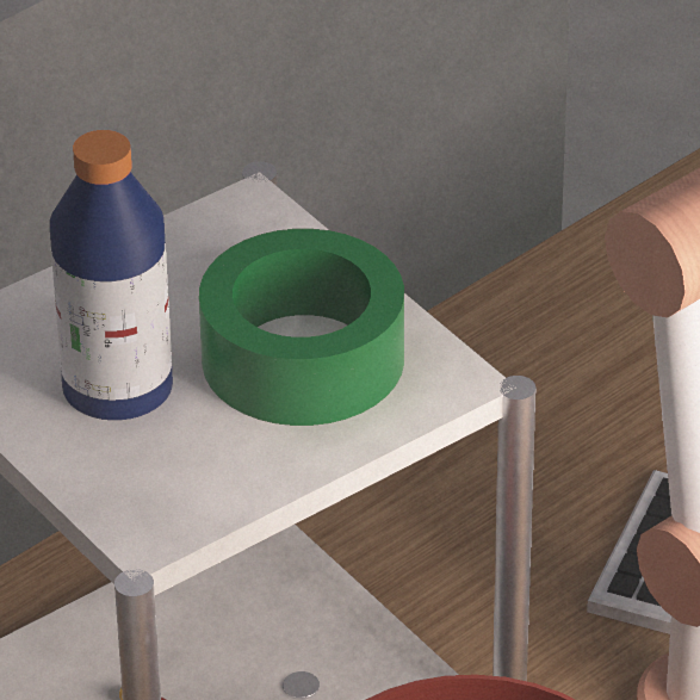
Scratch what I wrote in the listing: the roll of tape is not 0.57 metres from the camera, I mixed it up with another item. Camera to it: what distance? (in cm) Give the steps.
Physical size ≈ 11.0 cm
Edge pixels: (200, 327), (403, 327)
Apparent size = 403 - 200 = 203 px
Focal length ≈ 3780 px
Depth = focal length × physical size / apparent size = 3780 × 11.0 / 203 = 204.8 cm
